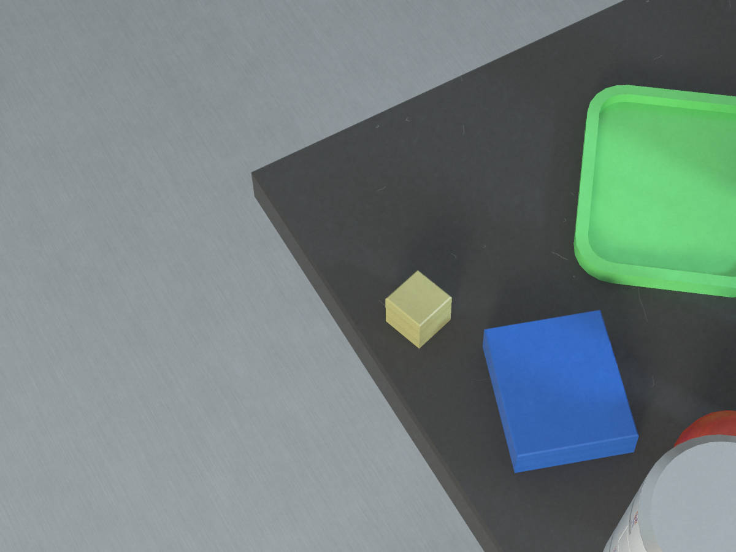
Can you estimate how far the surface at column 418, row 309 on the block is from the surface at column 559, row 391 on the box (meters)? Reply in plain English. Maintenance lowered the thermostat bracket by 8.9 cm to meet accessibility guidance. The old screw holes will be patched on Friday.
roughly 0.091 metres

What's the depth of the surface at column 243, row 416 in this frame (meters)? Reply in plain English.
The surface at column 243, row 416 sits about 1.87 metres away.

